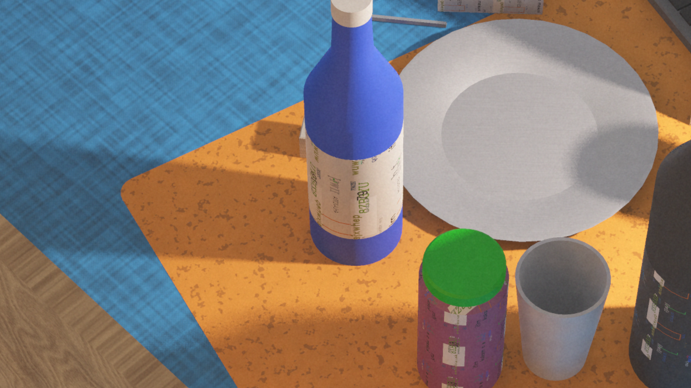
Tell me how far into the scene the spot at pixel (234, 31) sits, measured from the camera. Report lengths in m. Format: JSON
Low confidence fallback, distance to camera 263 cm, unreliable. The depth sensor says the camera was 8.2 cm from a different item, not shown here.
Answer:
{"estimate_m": 2.08}
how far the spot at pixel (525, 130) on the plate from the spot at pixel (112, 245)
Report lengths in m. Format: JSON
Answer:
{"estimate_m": 0.36}
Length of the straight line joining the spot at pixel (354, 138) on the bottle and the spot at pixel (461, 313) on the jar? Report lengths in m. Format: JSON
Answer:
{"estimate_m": 0.16}
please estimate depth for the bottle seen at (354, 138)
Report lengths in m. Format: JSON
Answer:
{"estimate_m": 1.8}
